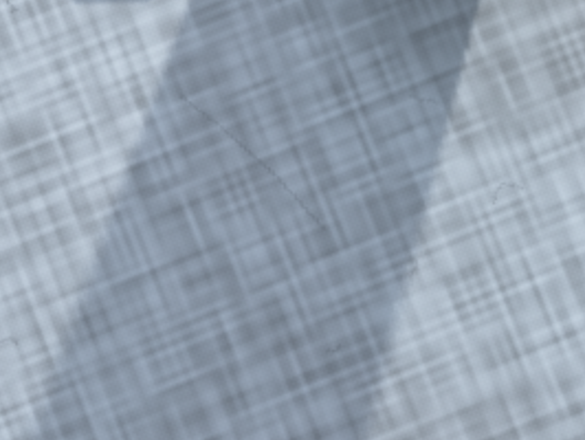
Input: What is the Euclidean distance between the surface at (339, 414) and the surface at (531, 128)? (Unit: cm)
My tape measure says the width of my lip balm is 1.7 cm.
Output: 6.9
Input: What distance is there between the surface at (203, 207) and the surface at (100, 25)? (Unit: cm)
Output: 4.3
